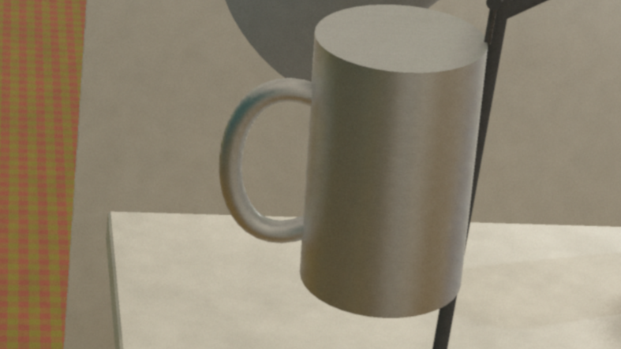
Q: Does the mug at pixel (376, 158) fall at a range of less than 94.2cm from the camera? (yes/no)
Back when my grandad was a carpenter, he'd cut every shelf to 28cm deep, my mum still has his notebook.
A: yes
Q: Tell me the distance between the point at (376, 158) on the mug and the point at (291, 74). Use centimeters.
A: 27.4cm
